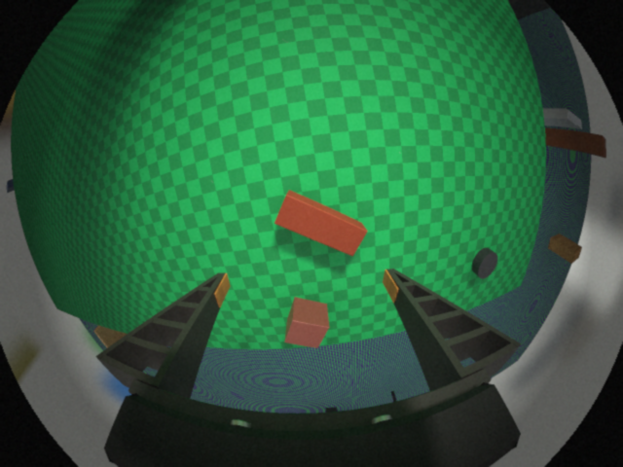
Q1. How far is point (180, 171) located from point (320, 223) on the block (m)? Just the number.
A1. 0.156

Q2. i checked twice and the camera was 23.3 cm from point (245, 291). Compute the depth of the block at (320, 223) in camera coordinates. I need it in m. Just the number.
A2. 0.175

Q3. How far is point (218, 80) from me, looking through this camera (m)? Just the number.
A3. 0.146

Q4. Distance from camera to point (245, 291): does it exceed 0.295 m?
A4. No

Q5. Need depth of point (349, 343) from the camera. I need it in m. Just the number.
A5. 1.515

